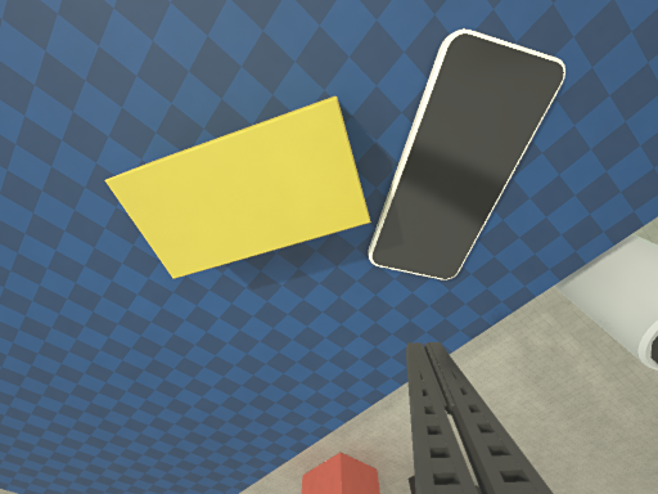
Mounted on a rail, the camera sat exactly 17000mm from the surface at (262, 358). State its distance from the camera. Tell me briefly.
About 269mm, going by the photo. Is 17000mm a typo?
